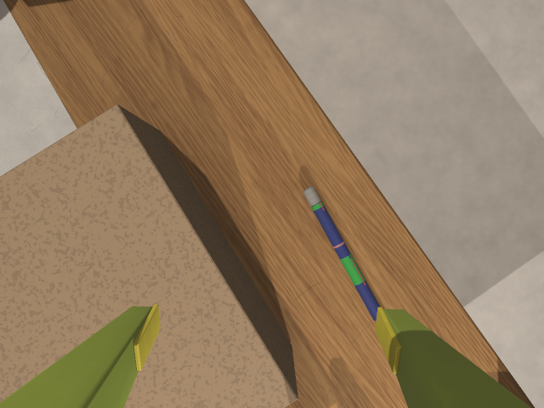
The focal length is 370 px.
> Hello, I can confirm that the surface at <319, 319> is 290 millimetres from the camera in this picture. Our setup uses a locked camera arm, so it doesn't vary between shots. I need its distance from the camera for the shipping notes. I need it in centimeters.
29 centimetres
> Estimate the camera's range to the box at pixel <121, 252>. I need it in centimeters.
20.9 centimetres
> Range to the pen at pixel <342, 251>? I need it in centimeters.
28 centimetres
